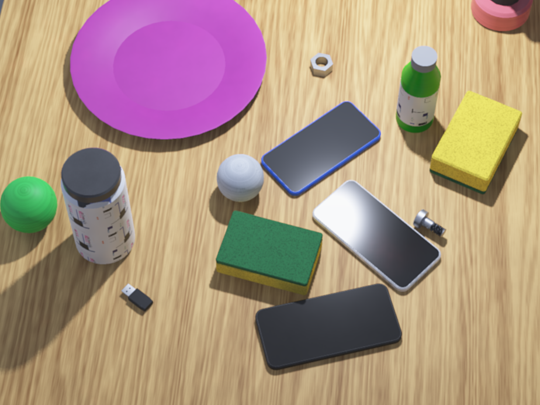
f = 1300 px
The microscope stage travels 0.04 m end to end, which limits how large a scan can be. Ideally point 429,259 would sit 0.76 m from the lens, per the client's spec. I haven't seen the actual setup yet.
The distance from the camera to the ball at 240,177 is 1.52 m.
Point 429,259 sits 1.52 m from the camera.
